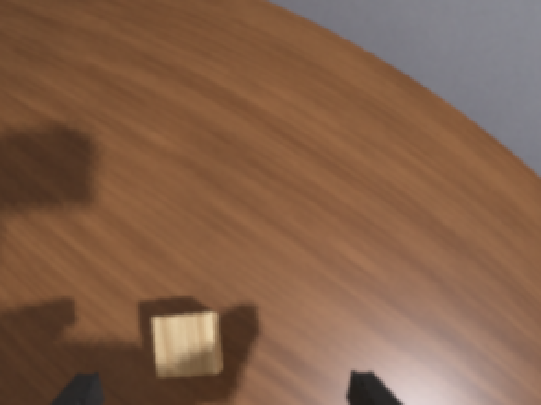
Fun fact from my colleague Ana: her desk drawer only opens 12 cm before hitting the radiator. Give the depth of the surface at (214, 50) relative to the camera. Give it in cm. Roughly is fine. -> Around 21 cm.
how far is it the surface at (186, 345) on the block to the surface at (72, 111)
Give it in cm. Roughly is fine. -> Around 14 cm.
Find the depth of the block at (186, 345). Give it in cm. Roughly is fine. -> Around 14 cm.
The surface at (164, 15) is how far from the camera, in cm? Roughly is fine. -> Around 22 cm.
